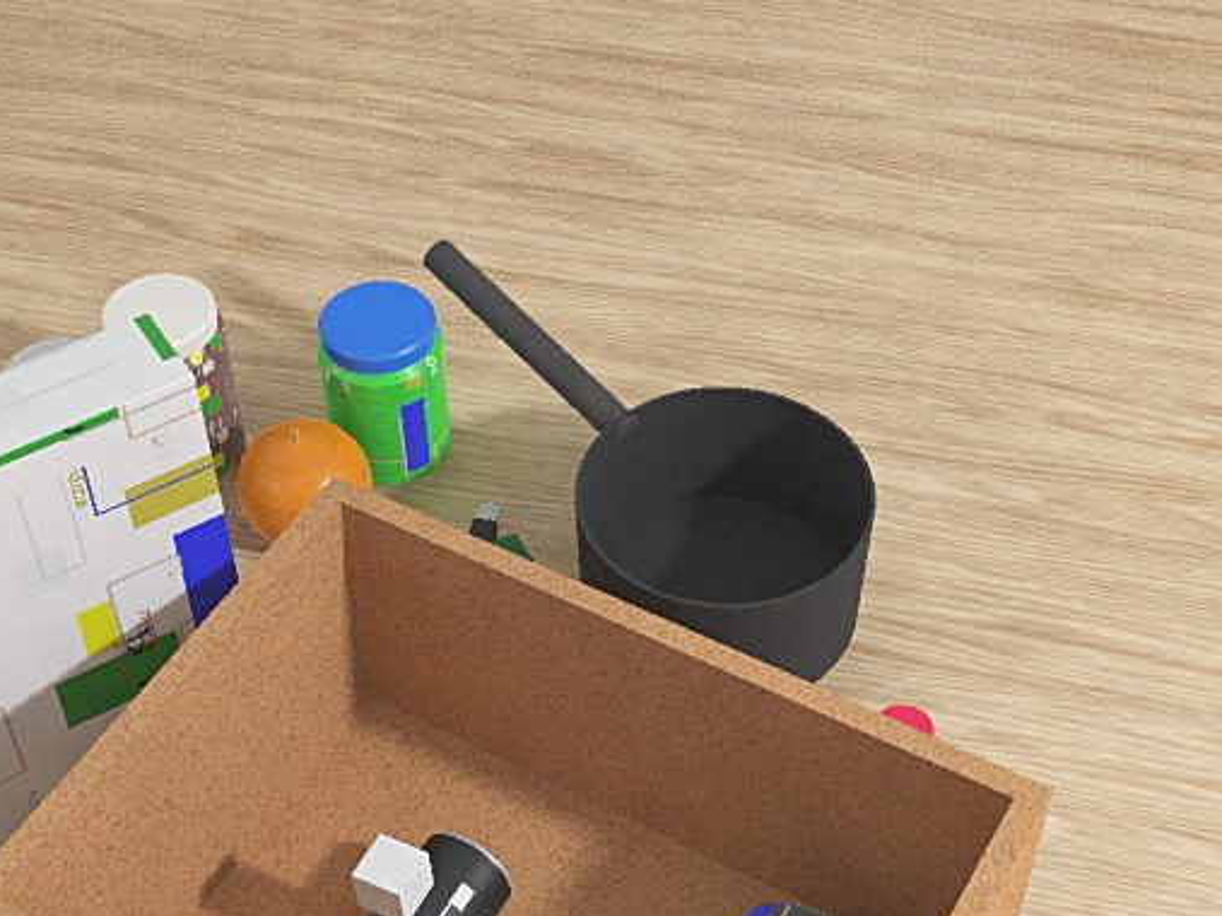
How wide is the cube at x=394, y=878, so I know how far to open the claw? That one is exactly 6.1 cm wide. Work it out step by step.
Actual span ~ 6.1 cm (from the question)
There's nothing to calculate: the width is 6.1 cm.
